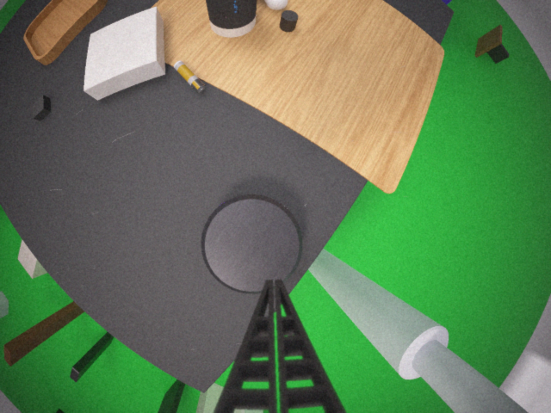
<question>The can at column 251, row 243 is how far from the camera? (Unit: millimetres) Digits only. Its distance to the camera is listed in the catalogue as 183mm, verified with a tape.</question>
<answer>183</answer>
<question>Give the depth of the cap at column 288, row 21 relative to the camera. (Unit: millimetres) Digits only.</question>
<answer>193</answer>
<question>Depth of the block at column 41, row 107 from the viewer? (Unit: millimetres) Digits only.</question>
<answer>169</answer>
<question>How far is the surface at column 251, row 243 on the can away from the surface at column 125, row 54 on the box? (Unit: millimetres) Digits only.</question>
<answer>223</answer>
